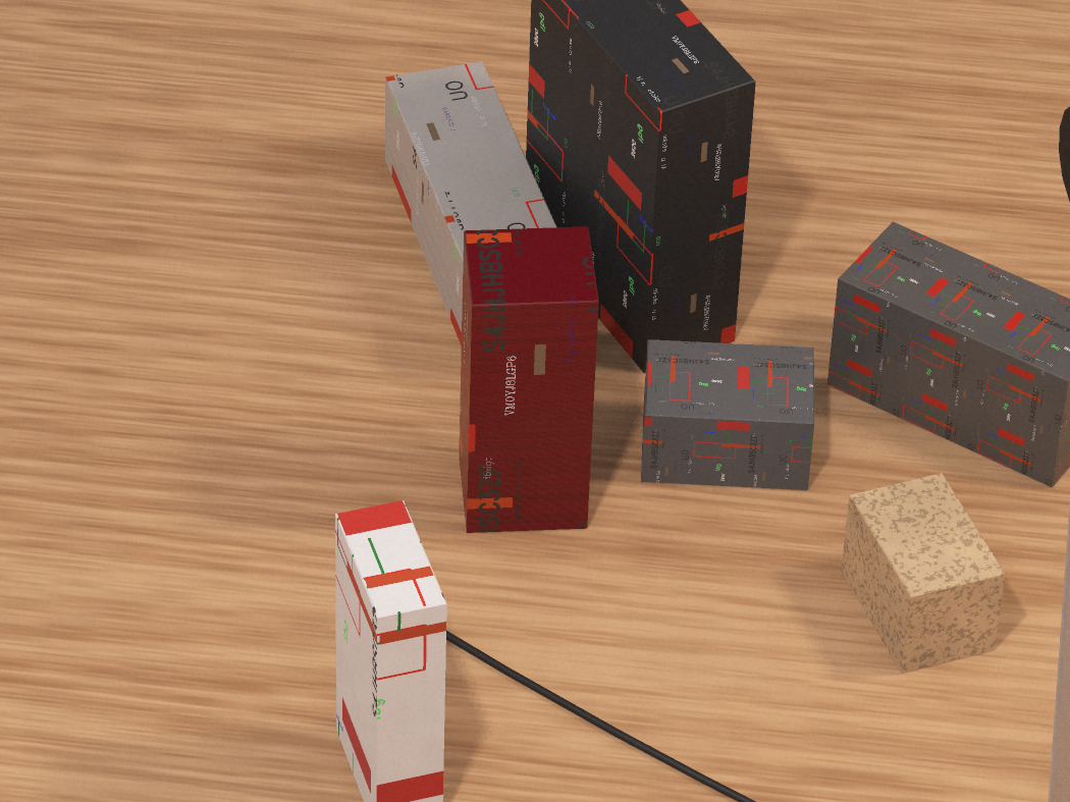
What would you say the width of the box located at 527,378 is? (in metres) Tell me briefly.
Just about 0.08 m.
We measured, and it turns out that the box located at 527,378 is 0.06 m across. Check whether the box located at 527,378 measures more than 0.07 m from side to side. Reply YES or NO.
NO
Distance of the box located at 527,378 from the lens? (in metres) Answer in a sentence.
The camera is 1.88 m from the box located at 527,378.
